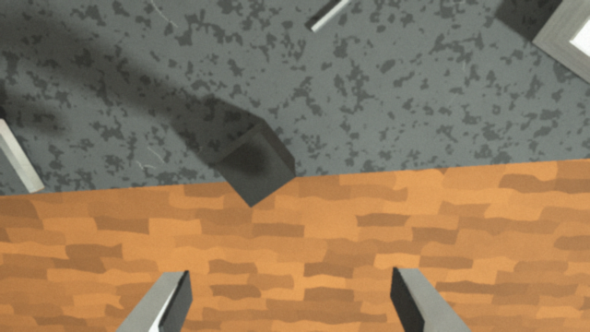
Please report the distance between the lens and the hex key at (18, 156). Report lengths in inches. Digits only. 6.5
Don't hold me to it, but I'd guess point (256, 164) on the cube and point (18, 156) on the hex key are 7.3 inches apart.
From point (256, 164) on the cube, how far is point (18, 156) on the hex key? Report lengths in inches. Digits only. 5
